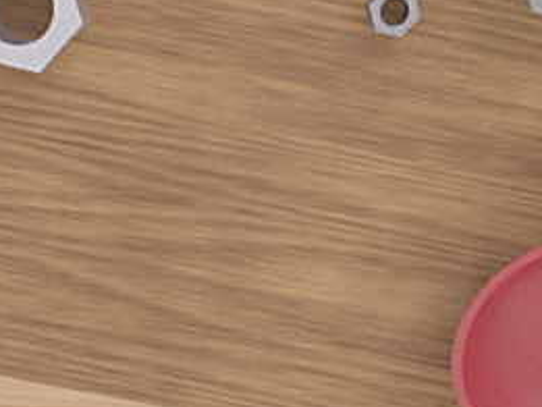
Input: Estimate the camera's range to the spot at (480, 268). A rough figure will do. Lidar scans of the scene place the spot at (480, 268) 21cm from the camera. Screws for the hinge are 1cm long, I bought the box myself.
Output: The depth is 21cm.
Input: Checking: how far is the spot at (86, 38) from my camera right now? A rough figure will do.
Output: The camera is 19cm from the spot at (86, 38).
